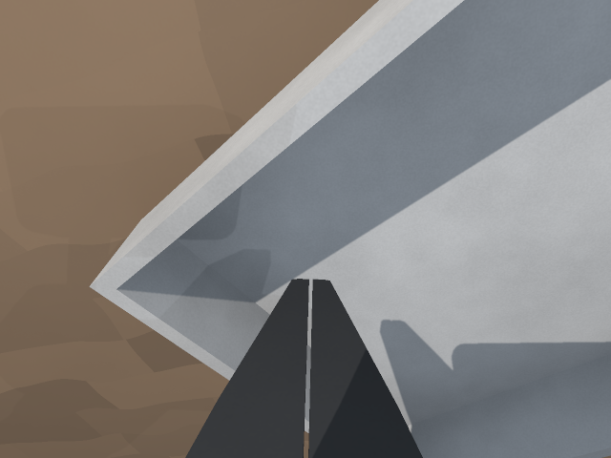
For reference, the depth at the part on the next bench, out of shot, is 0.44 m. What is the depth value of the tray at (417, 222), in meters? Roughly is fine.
0.15 m
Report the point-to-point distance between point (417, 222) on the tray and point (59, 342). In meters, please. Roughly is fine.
0.2 m
